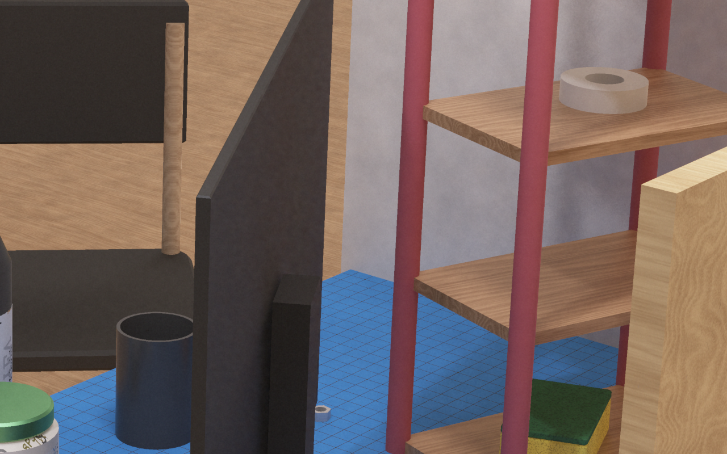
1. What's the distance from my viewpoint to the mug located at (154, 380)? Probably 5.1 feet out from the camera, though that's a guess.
6.8 feet.
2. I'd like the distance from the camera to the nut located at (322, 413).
7.1 feet.
